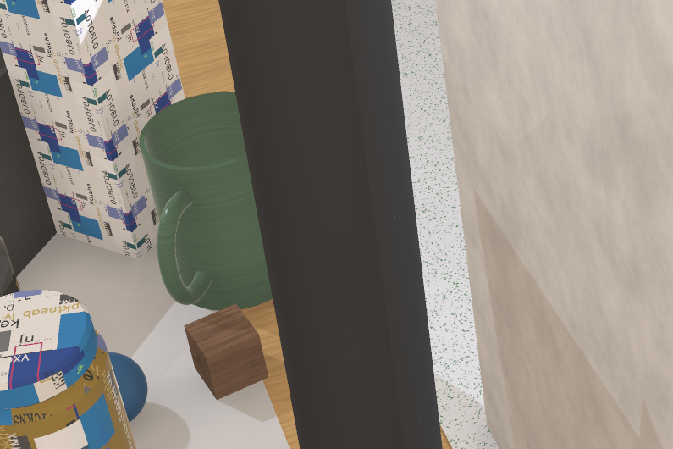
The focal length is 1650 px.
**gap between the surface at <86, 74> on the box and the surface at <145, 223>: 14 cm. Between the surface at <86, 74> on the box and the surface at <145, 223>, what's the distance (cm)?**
14 cm.

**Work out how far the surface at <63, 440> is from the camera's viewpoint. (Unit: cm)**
89.6 cm.

